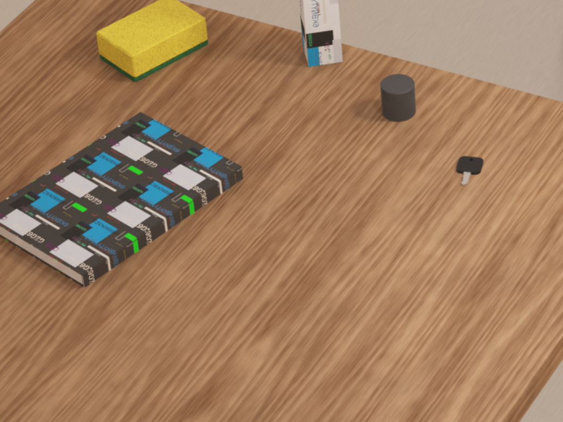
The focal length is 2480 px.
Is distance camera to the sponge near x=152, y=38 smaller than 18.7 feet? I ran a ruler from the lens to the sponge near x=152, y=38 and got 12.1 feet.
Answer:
Yes.
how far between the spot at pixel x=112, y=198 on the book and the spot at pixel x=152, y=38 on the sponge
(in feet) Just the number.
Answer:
1.1
